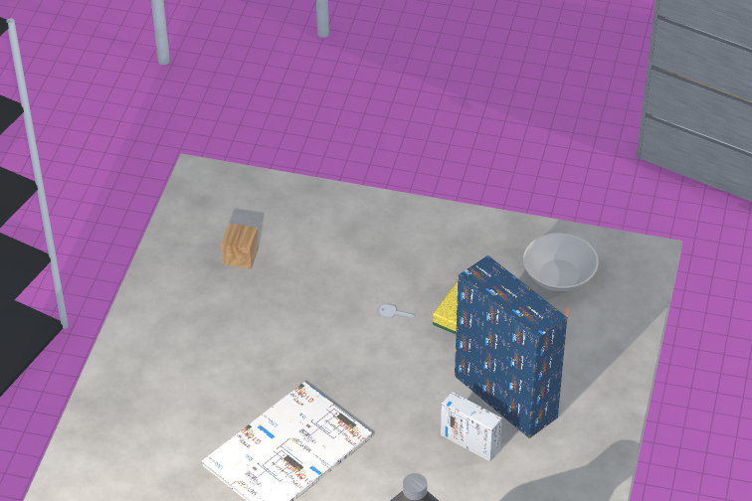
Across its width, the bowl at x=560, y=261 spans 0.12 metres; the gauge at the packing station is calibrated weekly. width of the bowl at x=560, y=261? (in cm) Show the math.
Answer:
Real size = 12.0 cm (your figure)
There's nothing to calculate: the width is 12.0 cm.
